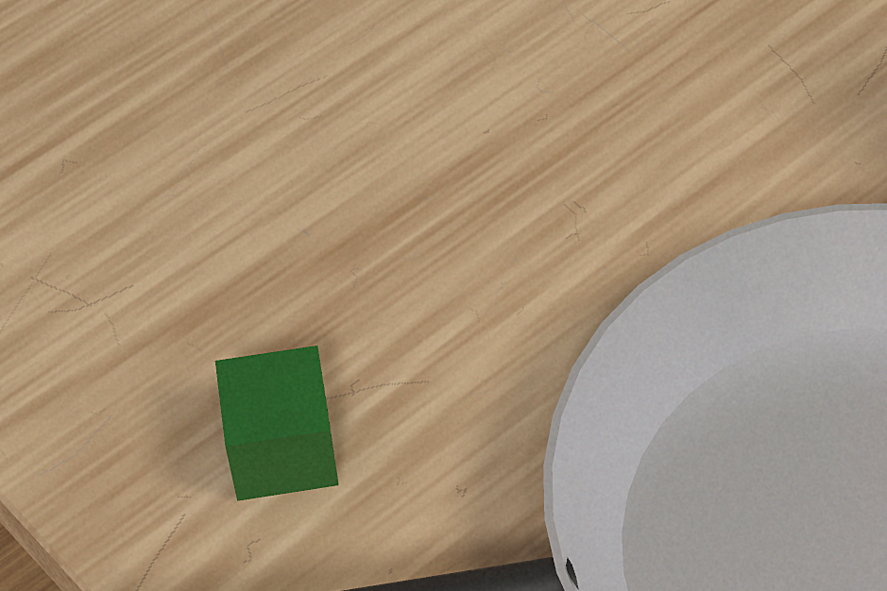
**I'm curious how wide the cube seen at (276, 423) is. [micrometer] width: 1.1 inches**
1.1 inches wide.

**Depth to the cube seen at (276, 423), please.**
The depth is 26 inches.

